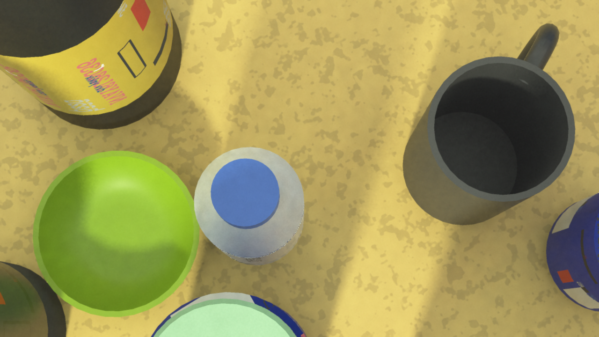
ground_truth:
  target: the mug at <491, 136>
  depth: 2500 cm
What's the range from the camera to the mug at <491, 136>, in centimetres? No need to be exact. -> About 55 cm, going by the photo. Is 2500 cm a typo?
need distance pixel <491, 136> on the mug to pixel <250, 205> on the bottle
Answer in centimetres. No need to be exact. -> About 17 cm
